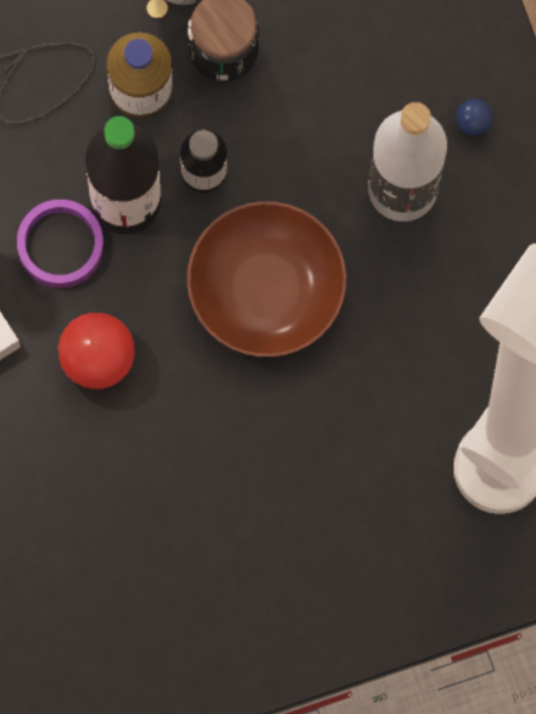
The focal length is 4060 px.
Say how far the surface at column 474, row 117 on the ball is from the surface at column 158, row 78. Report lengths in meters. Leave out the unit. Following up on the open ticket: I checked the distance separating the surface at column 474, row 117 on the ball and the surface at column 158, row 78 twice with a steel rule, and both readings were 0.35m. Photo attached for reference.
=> 0.35
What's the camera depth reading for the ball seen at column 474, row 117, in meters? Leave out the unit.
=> 4.41
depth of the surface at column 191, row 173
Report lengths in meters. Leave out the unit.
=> 4.36
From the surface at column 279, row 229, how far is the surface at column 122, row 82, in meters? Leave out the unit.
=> 0.24
